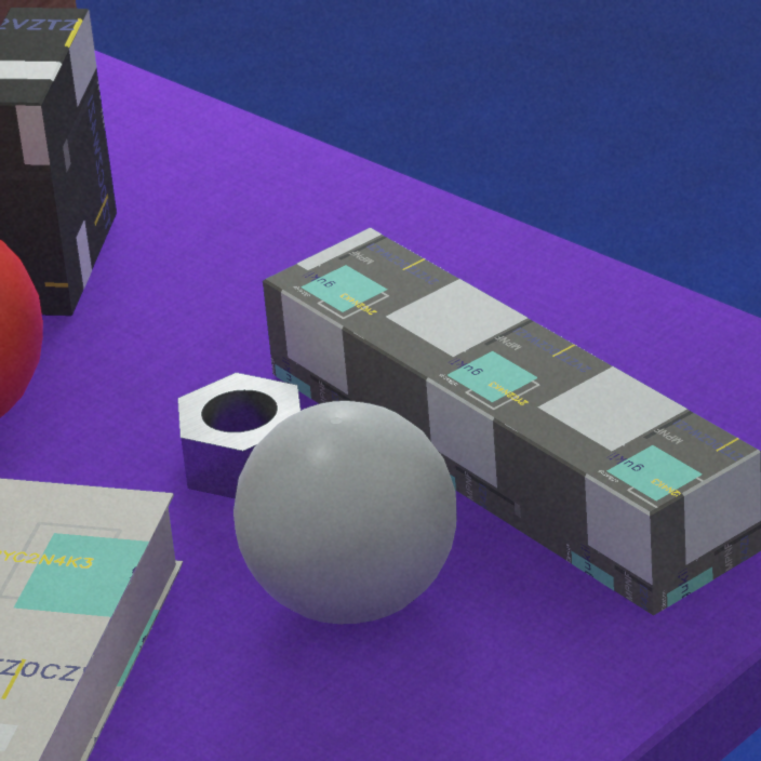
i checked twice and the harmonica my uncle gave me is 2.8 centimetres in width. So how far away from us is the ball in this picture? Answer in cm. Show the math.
Real span ≈ 6.5 cm
Endpoints: (246, 462), (444, 562)
Apparent span = sqrt((444 - 246)^2 + (562 - 462)^2) = 222 px
Focal length ≈ 3350 px
Distance from the camera = focal length * real span / apparent span = 3350 * 6.5 / 222 = 98.1 cm
